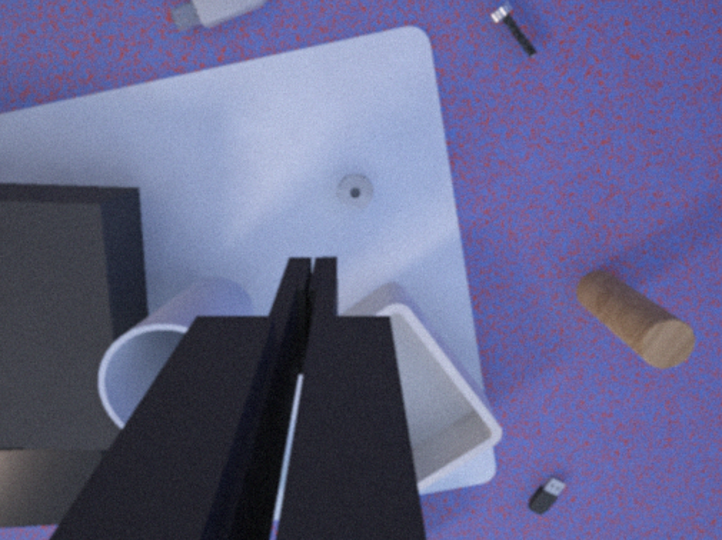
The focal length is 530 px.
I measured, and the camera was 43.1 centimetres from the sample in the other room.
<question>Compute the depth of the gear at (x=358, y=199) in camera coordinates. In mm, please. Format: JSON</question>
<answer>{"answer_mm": 333}</answer>
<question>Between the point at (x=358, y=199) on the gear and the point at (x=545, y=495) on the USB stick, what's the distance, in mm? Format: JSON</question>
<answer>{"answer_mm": 267}</answer>
